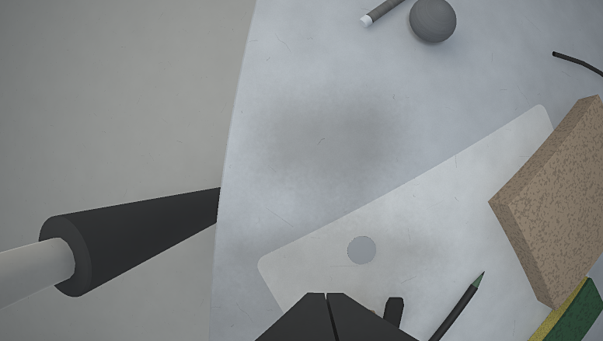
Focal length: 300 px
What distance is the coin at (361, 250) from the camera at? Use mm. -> About 244mm from the camera.
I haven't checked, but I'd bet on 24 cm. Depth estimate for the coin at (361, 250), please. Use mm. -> Roughly 244mm.
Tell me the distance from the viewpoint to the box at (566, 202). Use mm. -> 204mm from the camera.
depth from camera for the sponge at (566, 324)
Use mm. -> Close to 211mm.
